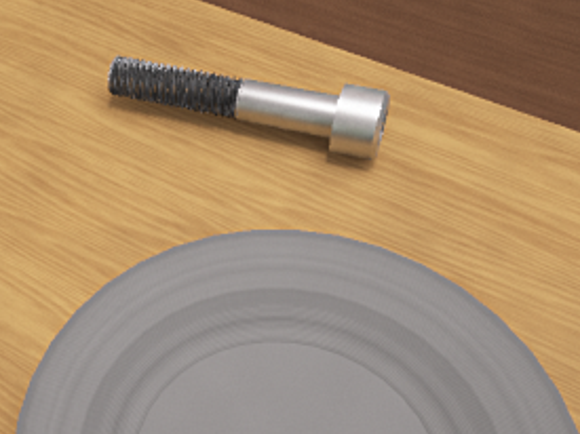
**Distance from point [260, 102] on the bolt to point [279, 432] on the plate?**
approx. 6 in

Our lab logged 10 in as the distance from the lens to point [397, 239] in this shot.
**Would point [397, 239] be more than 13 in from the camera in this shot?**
no

